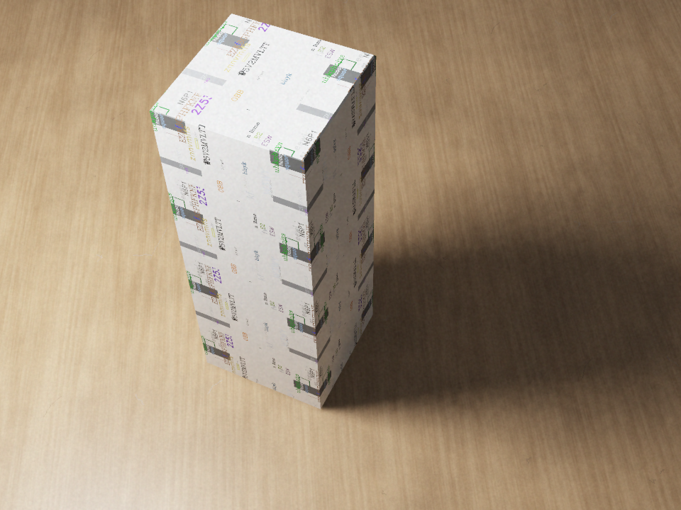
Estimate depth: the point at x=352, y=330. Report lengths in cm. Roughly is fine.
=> 54 centimetres.
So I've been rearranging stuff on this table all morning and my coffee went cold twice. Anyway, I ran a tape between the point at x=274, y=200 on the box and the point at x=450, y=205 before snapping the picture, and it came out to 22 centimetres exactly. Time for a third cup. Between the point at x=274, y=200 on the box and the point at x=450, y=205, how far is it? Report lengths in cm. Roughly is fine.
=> 22 centimetres.
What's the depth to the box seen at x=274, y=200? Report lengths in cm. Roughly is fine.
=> 39 centimetres.
